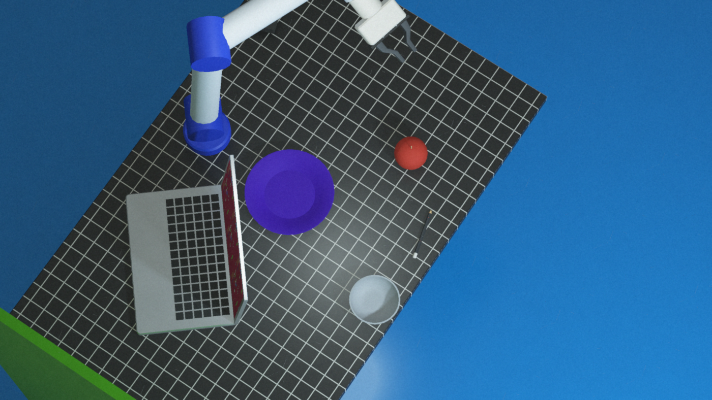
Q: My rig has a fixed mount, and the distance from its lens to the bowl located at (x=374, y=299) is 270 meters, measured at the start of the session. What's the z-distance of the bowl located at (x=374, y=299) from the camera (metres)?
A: Roughly 4.12 meters. The 270 meters figure must have the wrong number or unit.
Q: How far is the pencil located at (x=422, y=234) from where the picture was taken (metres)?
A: Around 4.16 meters.
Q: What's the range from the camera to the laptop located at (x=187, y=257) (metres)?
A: Around 4.14 meters.
